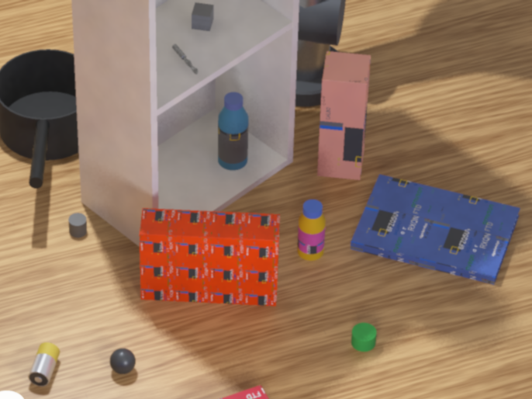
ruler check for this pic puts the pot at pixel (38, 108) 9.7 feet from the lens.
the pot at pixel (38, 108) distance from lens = 9.7 feet.
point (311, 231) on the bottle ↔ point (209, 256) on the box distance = 0.4 feet.
